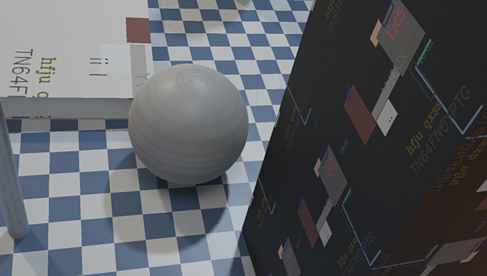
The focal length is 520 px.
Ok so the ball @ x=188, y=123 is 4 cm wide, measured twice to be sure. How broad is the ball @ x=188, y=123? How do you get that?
Real size ≈ 4.0 cm (as stated)
So the width is 4.0 cm.
